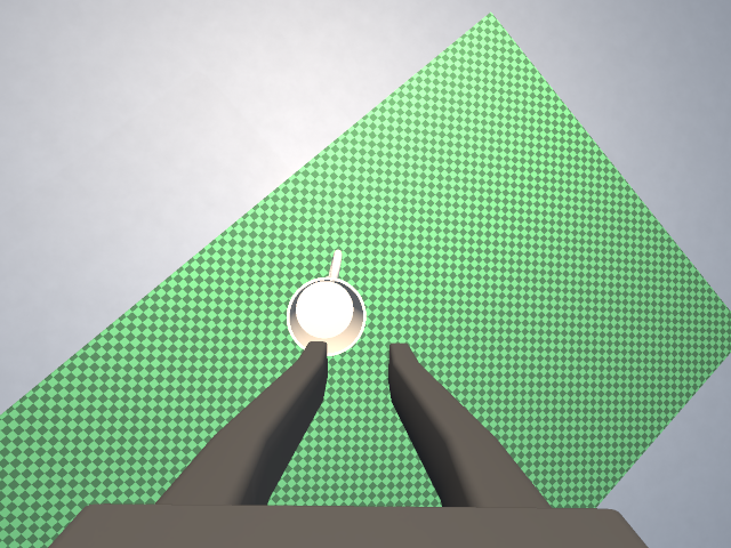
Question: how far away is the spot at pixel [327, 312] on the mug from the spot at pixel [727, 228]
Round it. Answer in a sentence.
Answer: The distance is about 190 cm.

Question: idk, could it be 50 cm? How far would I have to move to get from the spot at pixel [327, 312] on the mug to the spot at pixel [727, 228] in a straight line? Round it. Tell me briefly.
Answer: Somewhere around 190 cm.

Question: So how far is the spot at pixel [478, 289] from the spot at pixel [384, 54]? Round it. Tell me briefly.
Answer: About 115 cm apart.

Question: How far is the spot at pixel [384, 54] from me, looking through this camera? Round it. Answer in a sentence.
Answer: The depth is 128 cm.

